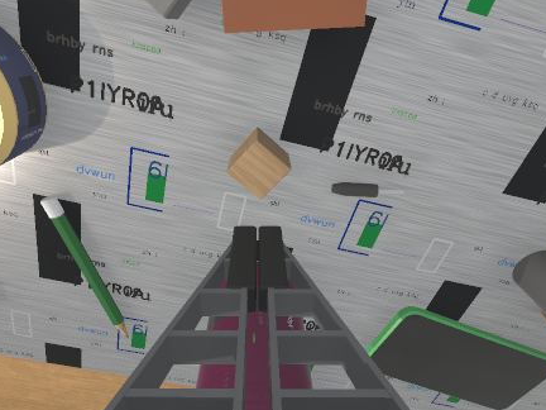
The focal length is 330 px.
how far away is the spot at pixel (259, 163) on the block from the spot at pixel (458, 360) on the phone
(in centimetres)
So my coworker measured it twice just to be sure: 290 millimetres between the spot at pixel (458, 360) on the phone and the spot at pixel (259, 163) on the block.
29

